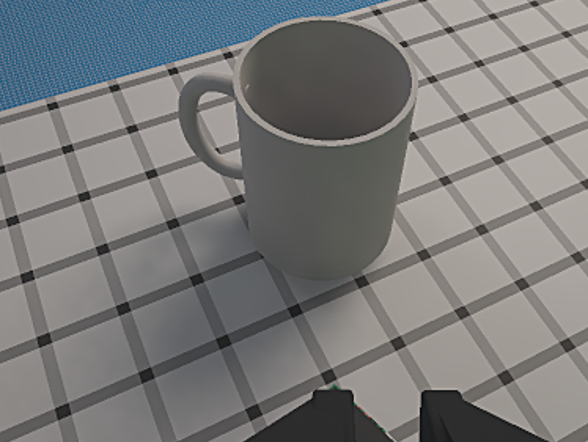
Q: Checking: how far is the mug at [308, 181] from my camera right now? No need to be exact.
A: 0.3 metres
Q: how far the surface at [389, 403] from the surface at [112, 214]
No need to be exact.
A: 0.19 metres
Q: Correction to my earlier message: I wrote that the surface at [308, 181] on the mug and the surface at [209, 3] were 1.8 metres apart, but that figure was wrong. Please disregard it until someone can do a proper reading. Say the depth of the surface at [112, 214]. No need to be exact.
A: 0.4 metres
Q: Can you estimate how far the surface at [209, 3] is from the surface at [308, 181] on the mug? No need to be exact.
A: 1.25 metres
